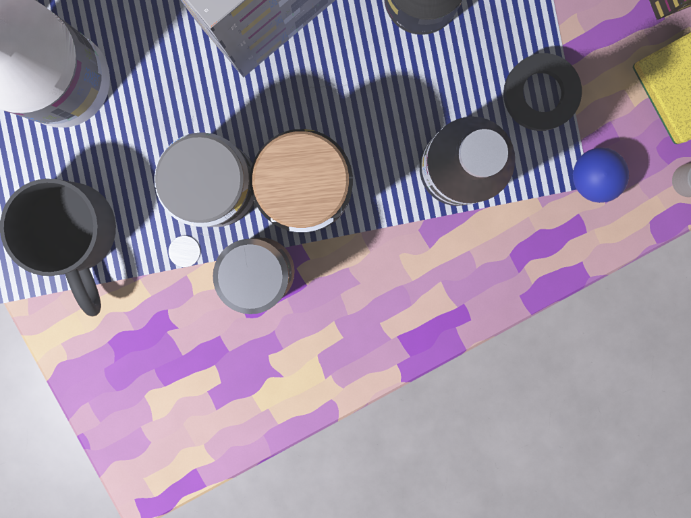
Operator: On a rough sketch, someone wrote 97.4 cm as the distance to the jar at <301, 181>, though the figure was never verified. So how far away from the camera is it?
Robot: 104.9 cm
